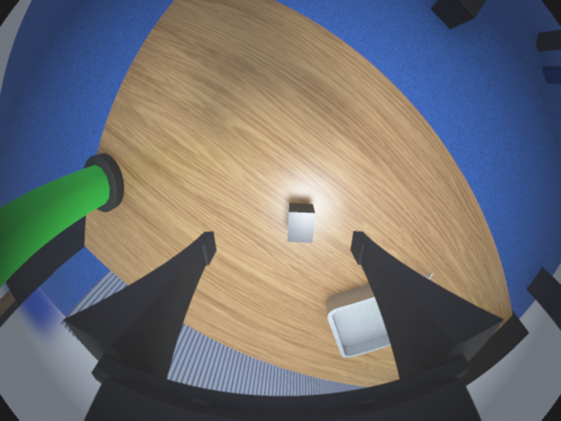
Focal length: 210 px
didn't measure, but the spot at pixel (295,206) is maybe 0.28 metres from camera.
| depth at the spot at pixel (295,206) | 0.229 metres |
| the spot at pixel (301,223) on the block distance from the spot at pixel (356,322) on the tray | 0.235 metres |
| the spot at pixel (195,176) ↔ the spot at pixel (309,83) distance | 0.167 metres |
